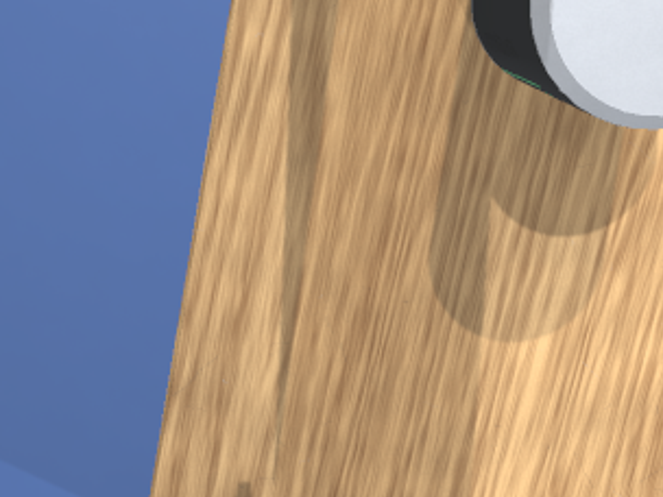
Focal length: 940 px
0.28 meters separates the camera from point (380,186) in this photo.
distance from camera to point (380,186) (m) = 0.28
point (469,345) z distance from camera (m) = 0.293
